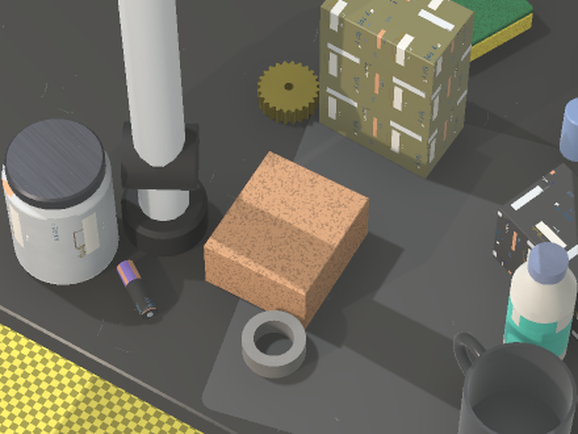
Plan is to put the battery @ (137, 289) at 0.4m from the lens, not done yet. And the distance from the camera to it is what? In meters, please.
2m.
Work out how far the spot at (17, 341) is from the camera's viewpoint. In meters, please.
2.7m.
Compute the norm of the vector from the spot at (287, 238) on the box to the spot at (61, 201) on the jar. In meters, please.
0.2m.
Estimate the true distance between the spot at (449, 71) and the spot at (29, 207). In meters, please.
0.3m.
